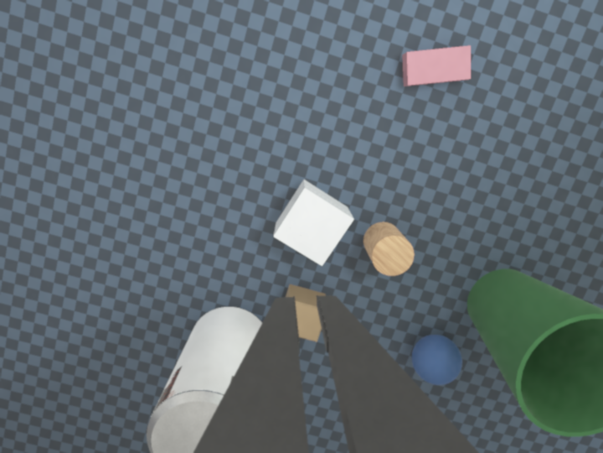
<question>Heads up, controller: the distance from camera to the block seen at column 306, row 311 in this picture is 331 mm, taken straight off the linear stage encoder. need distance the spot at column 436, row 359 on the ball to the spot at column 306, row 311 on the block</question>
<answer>110 mm</answer>
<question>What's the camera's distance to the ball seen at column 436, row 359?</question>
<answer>339 mm</answer>
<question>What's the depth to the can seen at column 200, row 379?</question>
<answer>261 mm</answer>
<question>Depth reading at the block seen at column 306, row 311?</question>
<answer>331 mm</answer>
